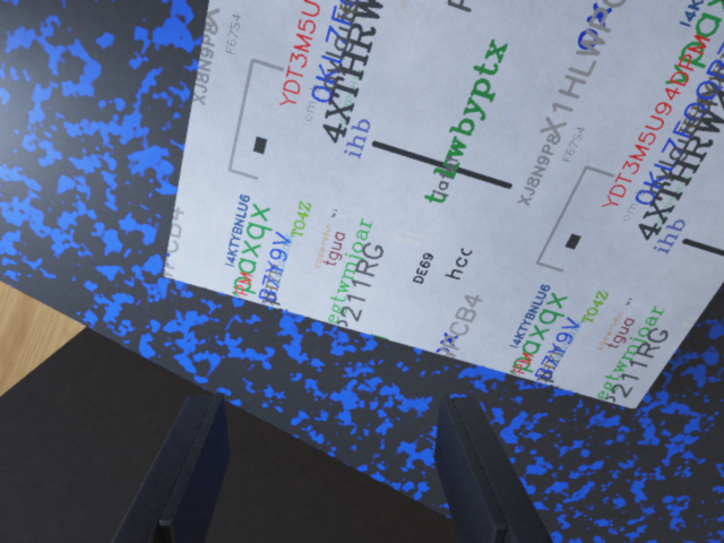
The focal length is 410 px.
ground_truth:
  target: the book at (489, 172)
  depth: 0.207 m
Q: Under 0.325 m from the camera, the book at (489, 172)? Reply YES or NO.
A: YES.
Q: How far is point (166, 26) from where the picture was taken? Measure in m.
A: That's 0.198 m.
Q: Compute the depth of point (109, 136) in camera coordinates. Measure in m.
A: The depth is 0.214 m.
